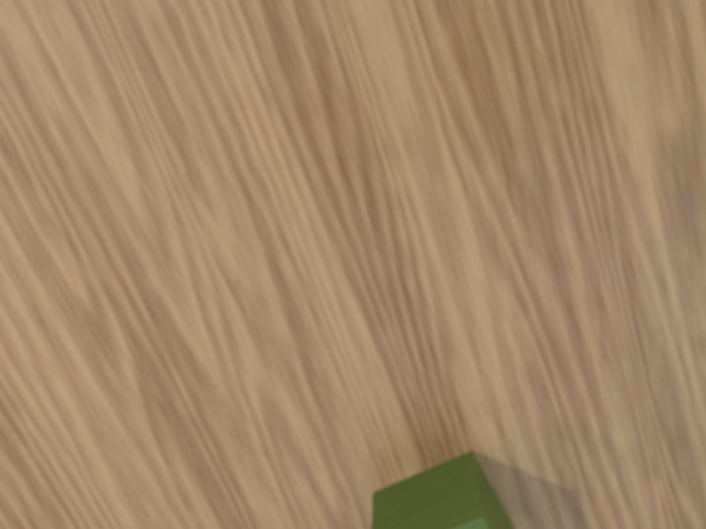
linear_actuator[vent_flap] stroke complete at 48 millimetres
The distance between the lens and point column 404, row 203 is 233 millimetres.
